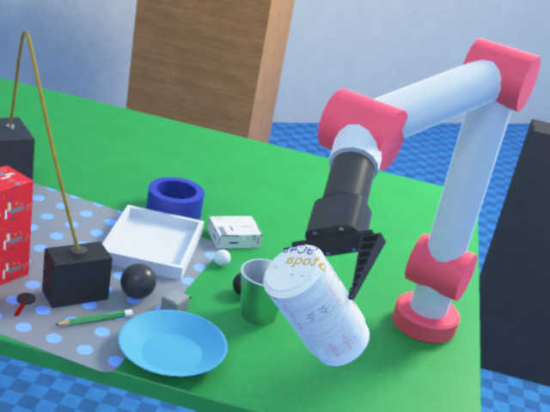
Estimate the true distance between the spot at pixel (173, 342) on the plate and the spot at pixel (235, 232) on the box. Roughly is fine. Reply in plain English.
~0.3 metres
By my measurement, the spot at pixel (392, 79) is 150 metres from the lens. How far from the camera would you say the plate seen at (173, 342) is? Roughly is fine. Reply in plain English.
The depth is 1.2 metres.
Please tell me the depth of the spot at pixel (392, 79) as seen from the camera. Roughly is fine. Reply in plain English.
That 150 metres doesn't fit this picture. I'd estimate 4.8 metres.
